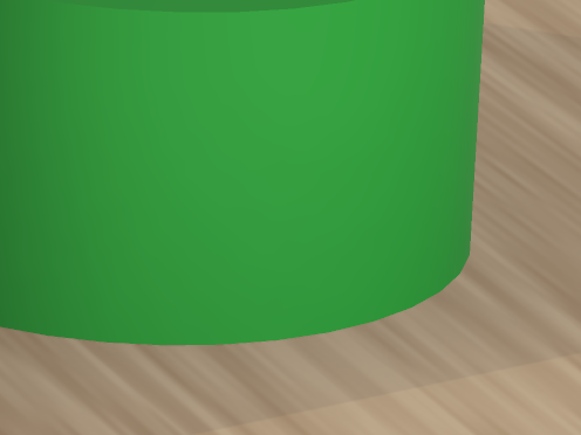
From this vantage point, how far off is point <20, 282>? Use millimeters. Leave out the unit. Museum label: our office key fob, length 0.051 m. 957
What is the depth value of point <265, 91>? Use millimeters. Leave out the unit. 947
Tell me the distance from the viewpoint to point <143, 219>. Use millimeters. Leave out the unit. 950
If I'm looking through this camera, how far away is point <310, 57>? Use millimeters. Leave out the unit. 948
